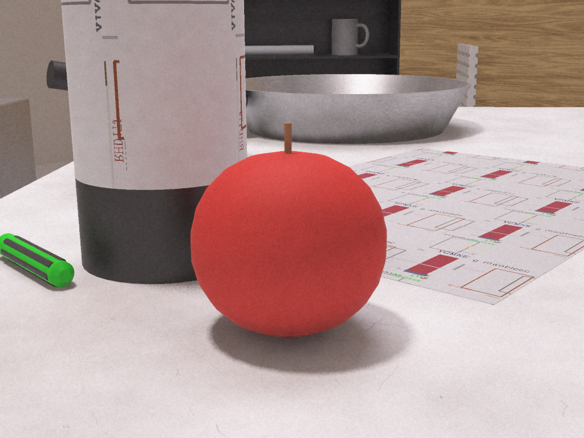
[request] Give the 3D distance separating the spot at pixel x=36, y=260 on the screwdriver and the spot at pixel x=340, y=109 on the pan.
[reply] 37.4 cm
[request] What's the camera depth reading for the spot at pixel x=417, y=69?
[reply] 436.5 cm
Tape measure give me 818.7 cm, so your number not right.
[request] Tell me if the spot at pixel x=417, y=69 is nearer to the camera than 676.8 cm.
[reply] nope
